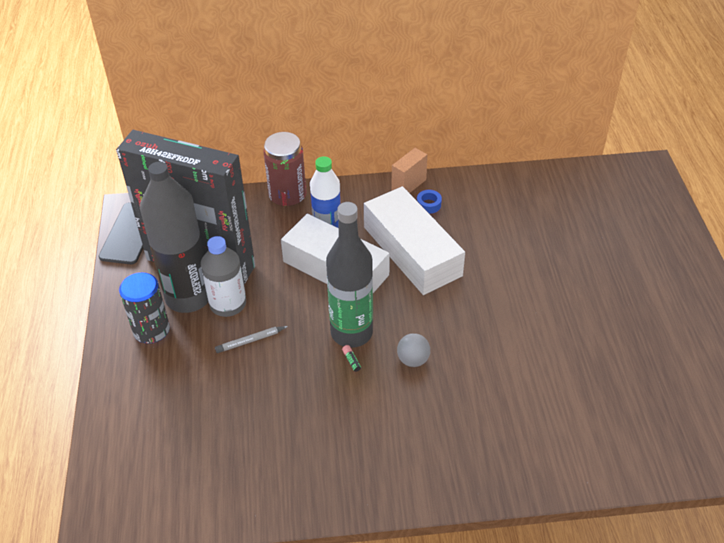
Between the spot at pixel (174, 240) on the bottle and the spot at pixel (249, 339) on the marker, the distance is 0.2 meters.
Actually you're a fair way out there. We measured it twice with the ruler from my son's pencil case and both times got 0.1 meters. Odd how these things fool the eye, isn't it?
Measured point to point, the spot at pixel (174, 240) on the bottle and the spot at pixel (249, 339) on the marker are 0.1 meters apart.
